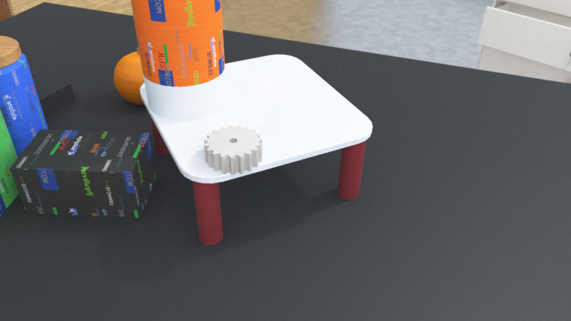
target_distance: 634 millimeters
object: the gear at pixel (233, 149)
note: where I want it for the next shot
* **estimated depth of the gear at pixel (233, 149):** 465 millimeters
